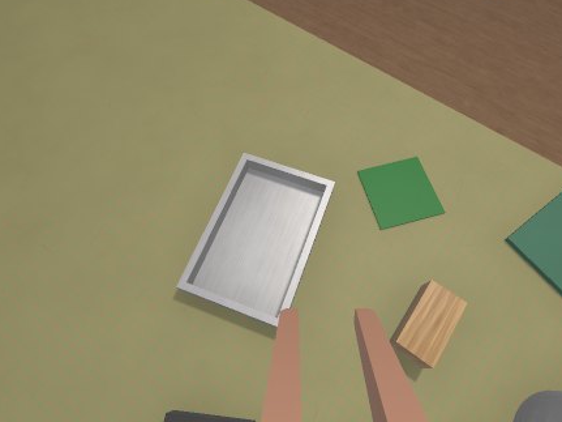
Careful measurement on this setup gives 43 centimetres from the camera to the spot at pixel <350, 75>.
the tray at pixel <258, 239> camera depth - 34 centimetres.
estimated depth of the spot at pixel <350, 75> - 43 centimetres.
